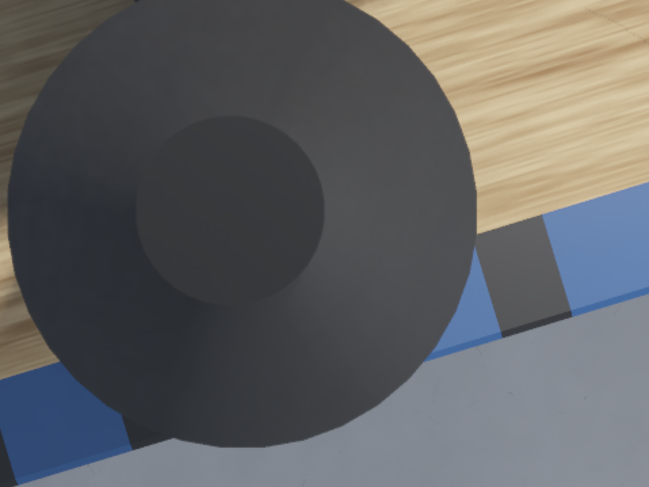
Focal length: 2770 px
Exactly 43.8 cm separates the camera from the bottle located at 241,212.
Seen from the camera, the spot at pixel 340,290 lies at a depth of 47.6 cm.
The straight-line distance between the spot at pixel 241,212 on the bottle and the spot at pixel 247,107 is 3.4 cm.
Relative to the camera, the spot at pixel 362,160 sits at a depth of 47.8 cm.
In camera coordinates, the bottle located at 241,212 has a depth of 43.8 cm.
